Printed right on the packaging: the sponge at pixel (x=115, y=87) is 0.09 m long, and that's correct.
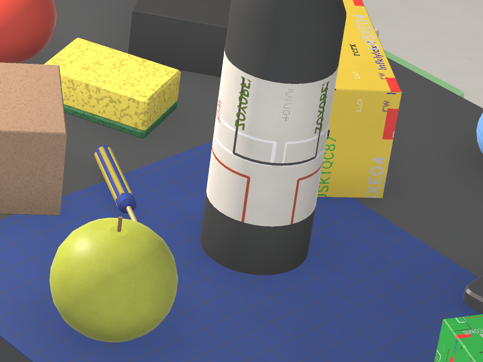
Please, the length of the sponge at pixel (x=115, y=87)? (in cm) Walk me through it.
Physical span = 9.0 cm (your figure)
So the length is 9.0 cm.
